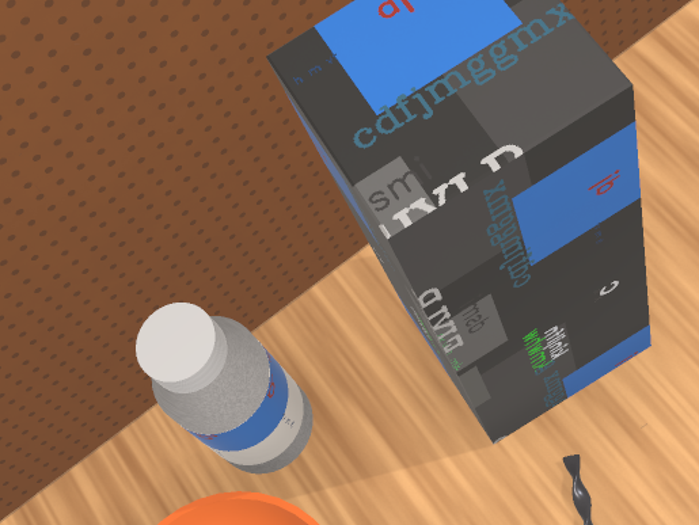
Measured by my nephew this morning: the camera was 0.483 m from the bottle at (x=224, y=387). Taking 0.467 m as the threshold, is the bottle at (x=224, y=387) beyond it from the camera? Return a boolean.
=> true
